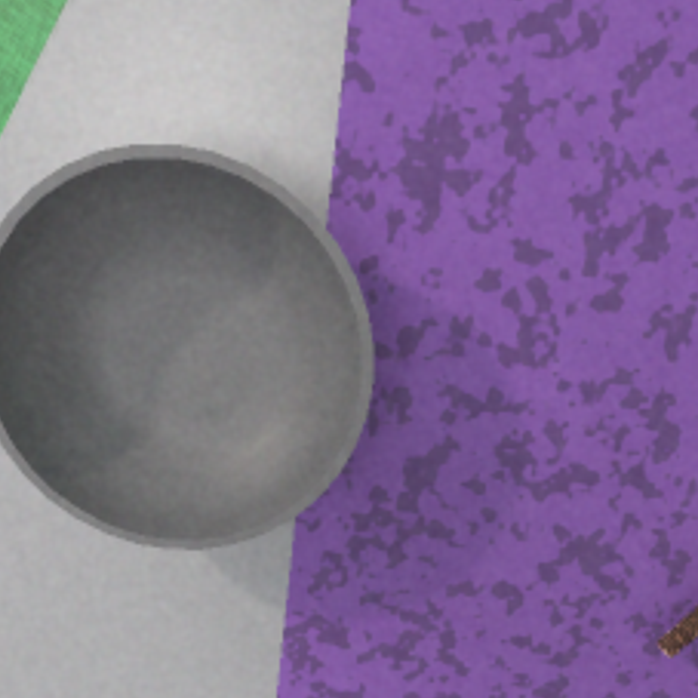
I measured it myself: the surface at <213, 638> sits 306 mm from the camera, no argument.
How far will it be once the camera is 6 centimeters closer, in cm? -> 24.6 centimeters
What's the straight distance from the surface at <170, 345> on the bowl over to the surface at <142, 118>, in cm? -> 6.8 centimeters
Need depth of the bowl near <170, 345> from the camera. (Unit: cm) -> 28.1 centimeters
